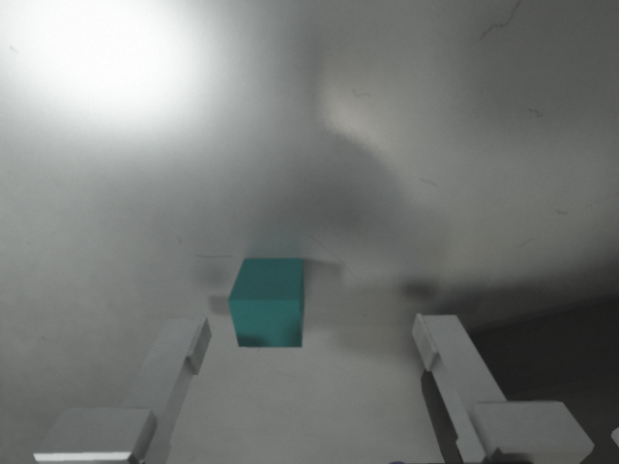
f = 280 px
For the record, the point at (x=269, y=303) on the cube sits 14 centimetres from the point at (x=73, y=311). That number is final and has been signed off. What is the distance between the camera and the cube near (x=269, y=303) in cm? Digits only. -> 12.5
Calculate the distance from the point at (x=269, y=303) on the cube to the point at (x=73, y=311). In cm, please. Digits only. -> 14
